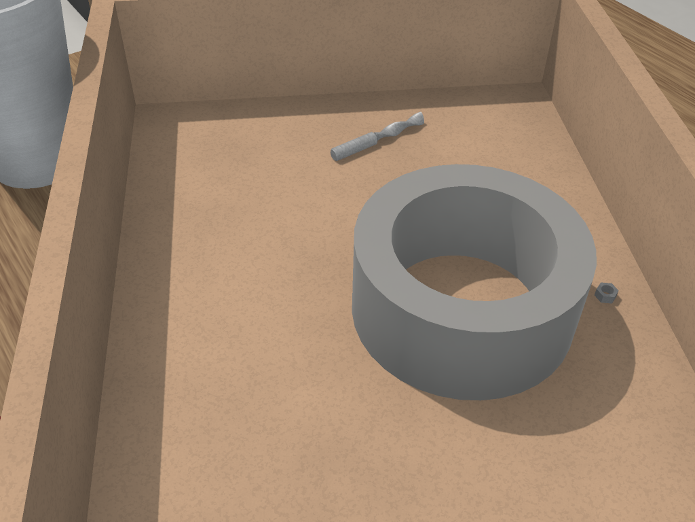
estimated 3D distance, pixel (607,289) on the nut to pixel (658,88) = 10.8cm
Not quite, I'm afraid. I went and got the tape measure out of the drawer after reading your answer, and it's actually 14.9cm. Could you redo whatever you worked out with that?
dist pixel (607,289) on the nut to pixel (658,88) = 14.9cm
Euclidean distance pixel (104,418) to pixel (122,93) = 29.1cm
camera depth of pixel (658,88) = 57.2cm
